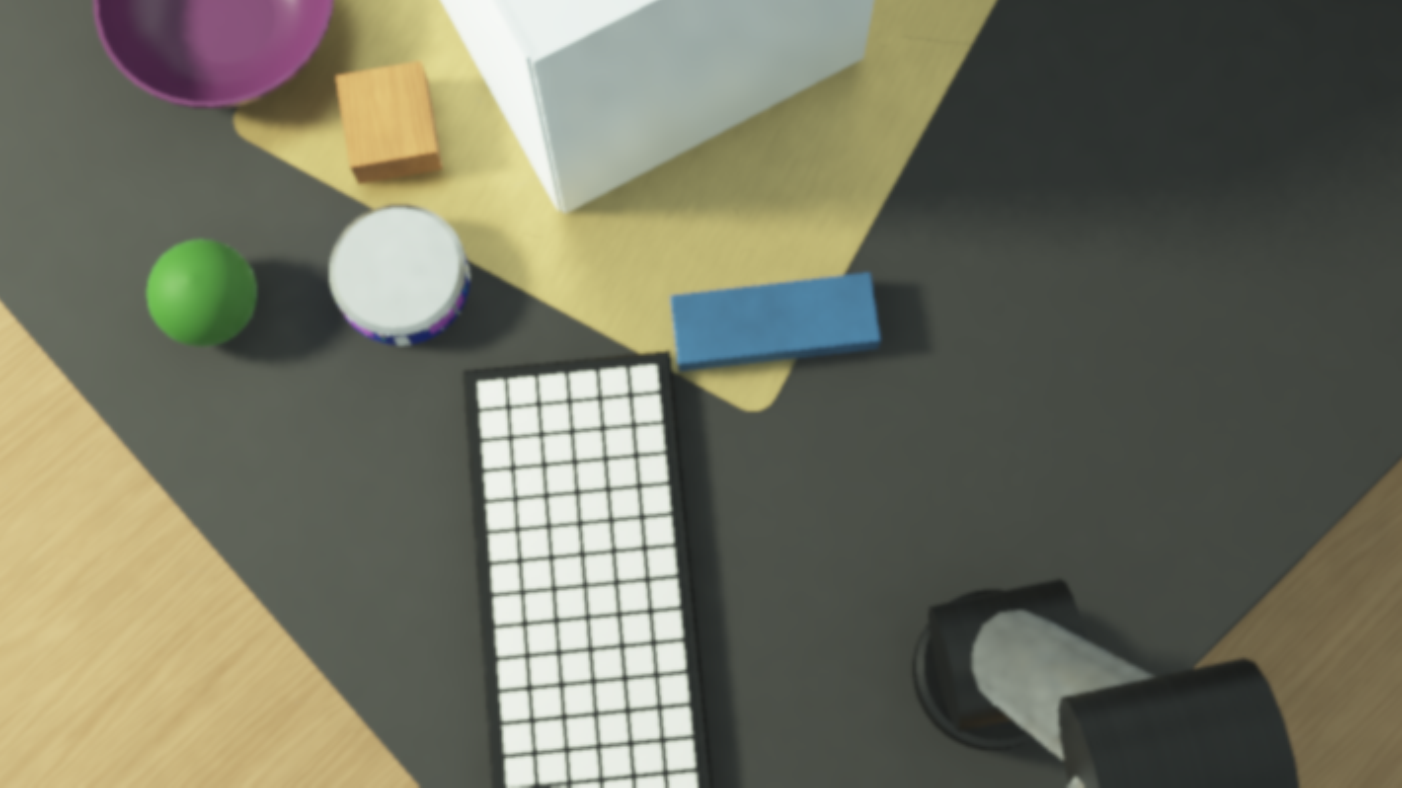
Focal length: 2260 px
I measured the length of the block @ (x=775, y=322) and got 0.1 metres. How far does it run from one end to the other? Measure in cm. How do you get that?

Physical size = 10.0 cm (your figure)
So the length is 10.0 cm.
